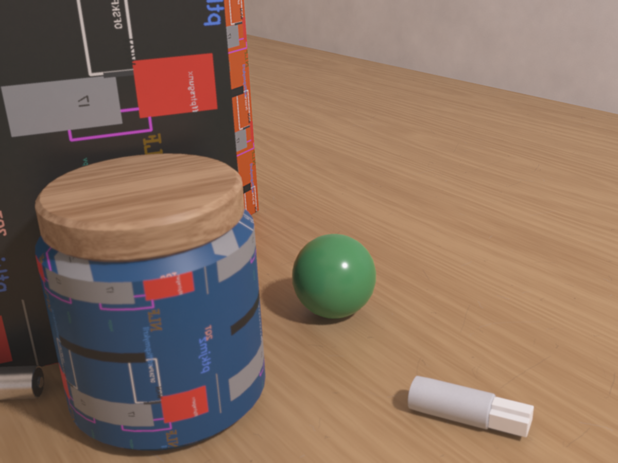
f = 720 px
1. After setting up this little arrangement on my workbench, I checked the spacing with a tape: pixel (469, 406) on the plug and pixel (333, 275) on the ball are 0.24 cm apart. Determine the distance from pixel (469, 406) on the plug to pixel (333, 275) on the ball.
About 9.3 cm, going by the photo. Is 0.24 cm a typo?
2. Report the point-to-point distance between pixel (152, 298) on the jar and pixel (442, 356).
14.8 cm
